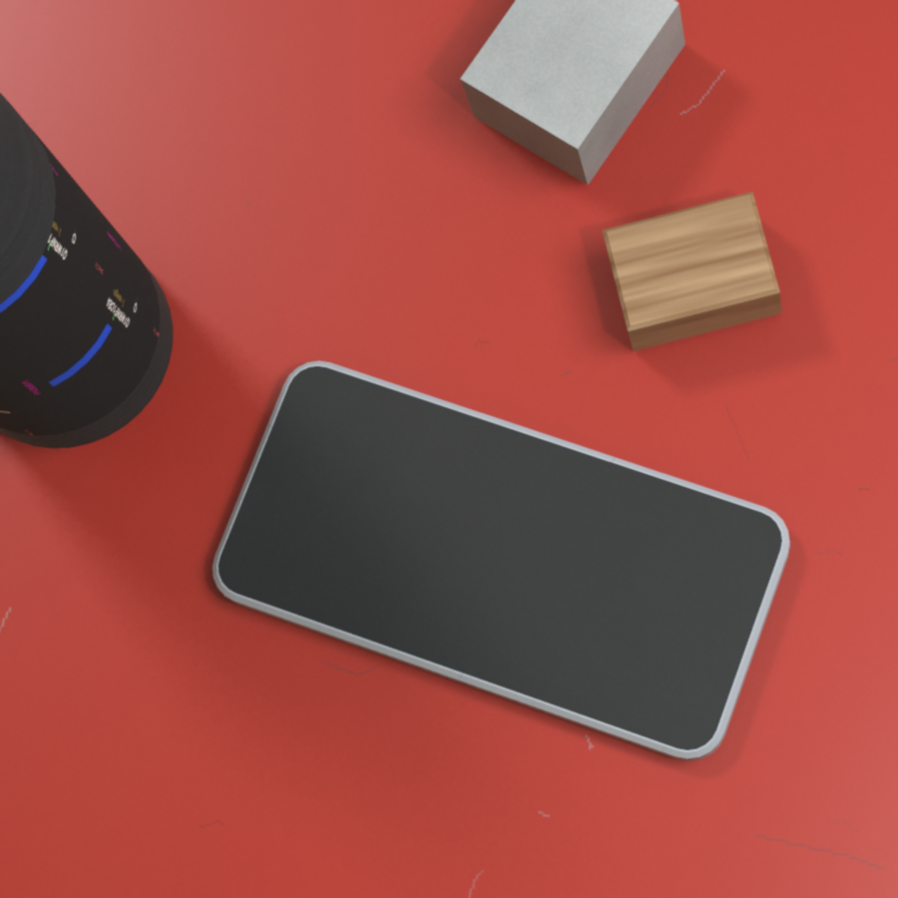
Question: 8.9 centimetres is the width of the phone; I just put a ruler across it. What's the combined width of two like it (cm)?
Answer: 17.8 centimetres

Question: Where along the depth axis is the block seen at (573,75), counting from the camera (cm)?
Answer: 87.5 centimetres

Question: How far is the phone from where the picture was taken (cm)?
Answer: 86.1 centimetres

